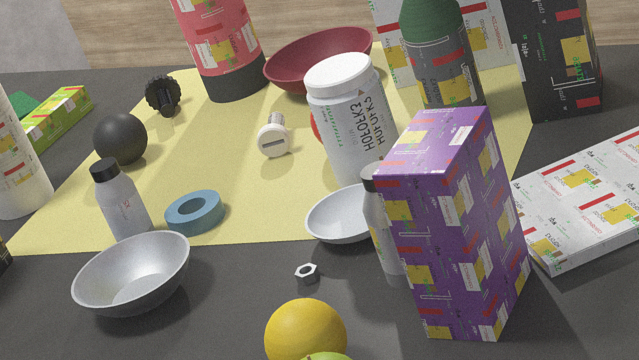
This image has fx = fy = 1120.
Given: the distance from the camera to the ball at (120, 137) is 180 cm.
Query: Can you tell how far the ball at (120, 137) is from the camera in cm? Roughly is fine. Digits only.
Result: 180
